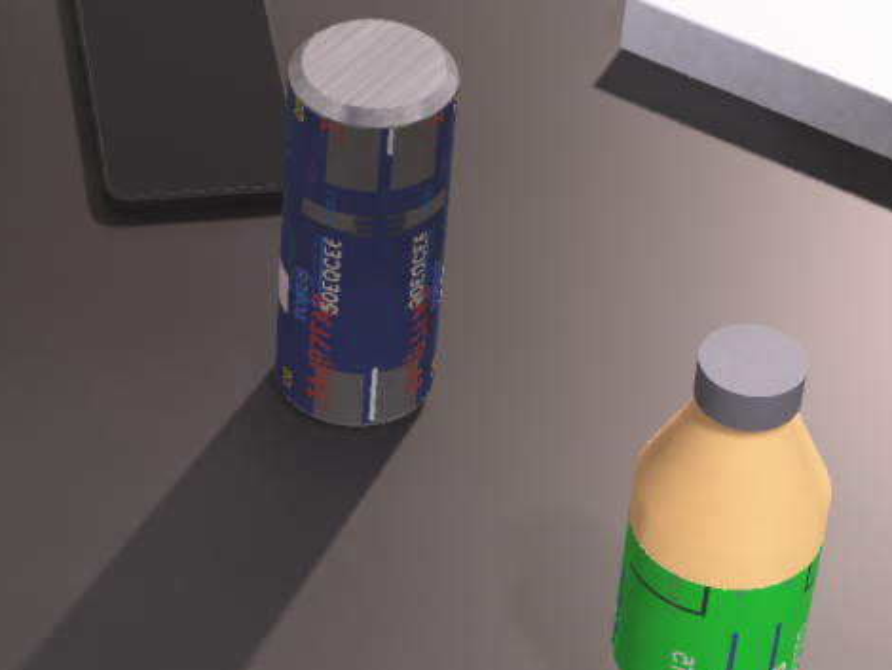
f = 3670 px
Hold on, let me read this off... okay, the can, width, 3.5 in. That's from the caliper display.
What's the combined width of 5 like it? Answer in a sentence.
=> That comes to 17.5 in.
